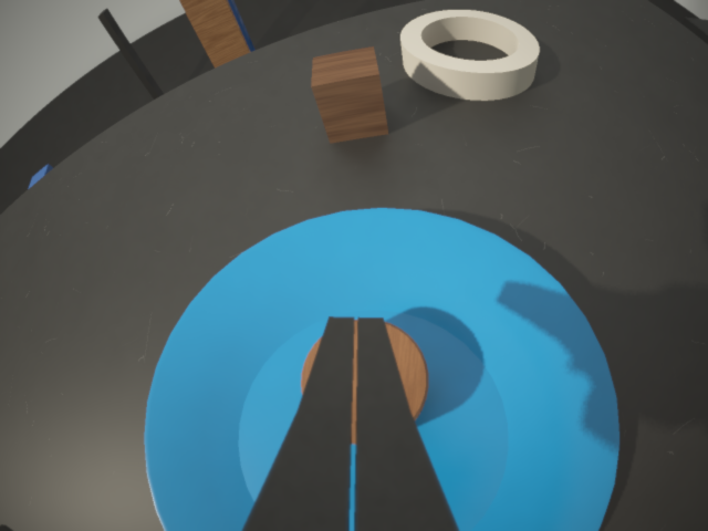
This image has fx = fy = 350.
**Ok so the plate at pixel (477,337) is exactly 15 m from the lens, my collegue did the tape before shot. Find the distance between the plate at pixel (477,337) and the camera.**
I think there's been a mix-up: it looks like 14.6 centimetres, not 15 m.

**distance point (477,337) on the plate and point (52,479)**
29 centimetres

